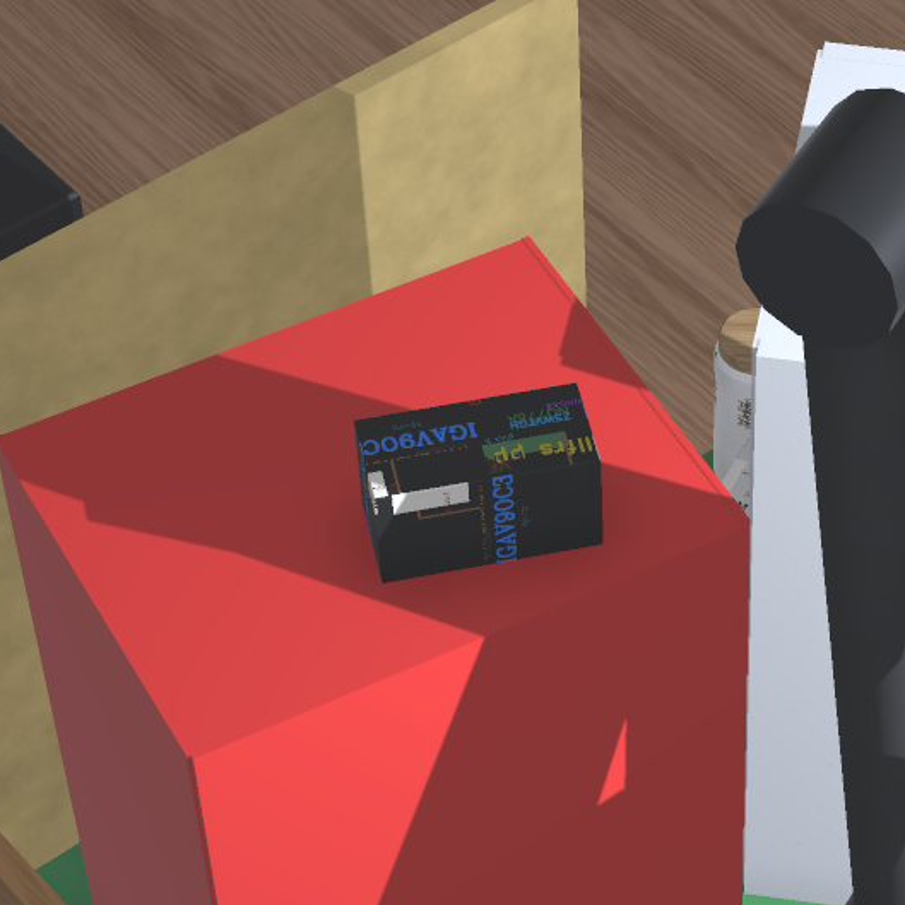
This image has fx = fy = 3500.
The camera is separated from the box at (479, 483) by 6.5 ft.
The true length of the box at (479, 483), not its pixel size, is 0.4 ft.
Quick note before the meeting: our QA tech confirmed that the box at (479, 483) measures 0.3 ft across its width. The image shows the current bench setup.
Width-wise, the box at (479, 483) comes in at 0.3 ft.
